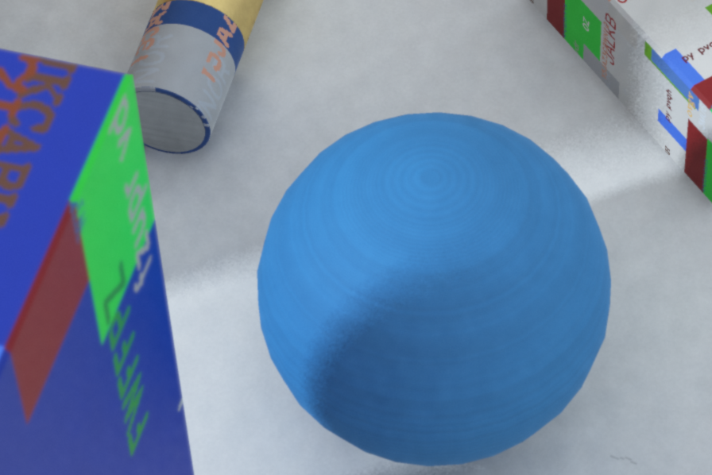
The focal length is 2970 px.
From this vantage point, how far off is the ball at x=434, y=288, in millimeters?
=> about 528 mm
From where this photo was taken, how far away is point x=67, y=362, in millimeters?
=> about 410 mm
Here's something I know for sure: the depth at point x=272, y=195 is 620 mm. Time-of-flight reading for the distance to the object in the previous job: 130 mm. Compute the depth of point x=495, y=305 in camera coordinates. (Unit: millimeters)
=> about 530 mm
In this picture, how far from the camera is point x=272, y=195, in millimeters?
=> 620 mm
